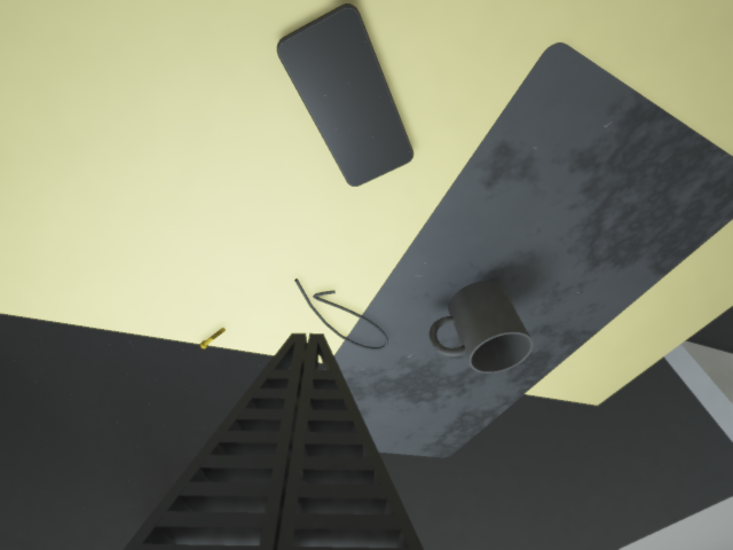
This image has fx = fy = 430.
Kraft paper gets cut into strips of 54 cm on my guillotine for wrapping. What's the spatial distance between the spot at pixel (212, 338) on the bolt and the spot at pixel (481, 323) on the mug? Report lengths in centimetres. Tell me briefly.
Roughly 32.5 centimeters.

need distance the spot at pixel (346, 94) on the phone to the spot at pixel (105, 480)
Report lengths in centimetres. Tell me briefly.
Roughly 222.8 centimeters in a straight line.

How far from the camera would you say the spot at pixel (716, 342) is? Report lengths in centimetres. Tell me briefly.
Depth: 195.4 centimeters.

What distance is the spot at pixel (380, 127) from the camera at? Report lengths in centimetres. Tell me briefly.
Approximately 38.2 centimeters.

